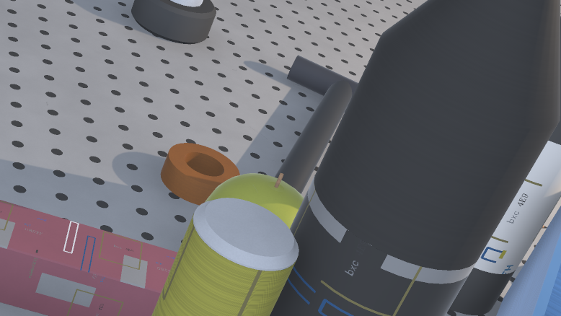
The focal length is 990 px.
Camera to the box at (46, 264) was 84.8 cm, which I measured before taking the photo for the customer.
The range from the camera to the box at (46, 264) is 84.8 cm.
